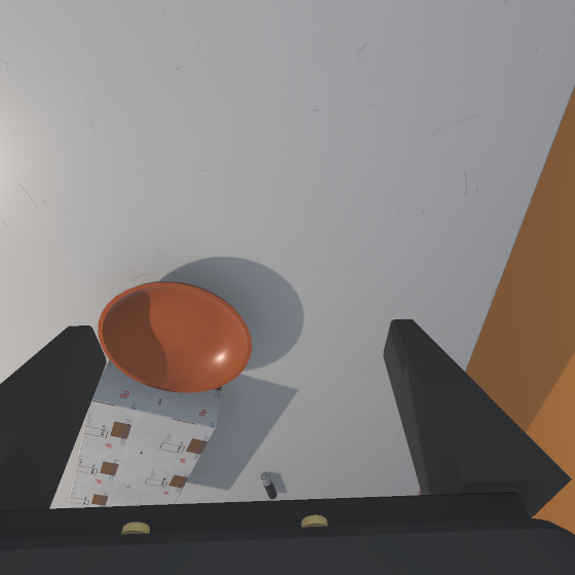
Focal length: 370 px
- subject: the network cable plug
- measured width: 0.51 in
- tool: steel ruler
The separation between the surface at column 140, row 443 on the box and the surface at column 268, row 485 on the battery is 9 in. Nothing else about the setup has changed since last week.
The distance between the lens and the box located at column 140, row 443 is 15 in.
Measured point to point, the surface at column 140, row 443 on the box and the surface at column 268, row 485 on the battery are 9 in apart.
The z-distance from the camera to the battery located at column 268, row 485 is 21 in.
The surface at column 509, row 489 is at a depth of 4 in.
